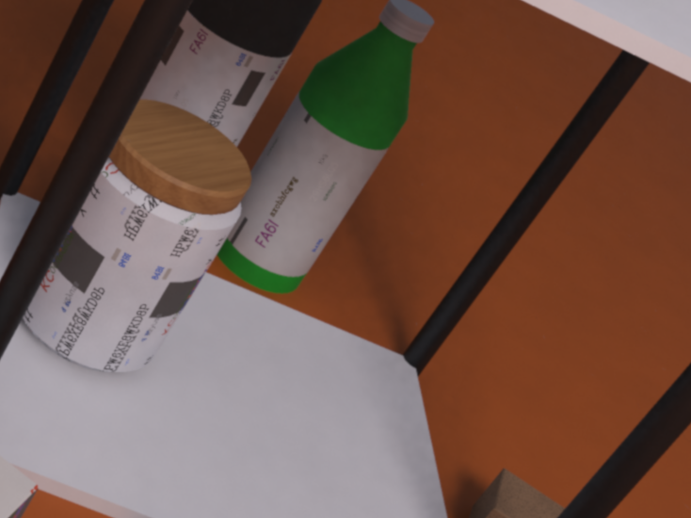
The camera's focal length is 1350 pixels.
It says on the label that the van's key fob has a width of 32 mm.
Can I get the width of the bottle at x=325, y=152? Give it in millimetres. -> 64 mm.
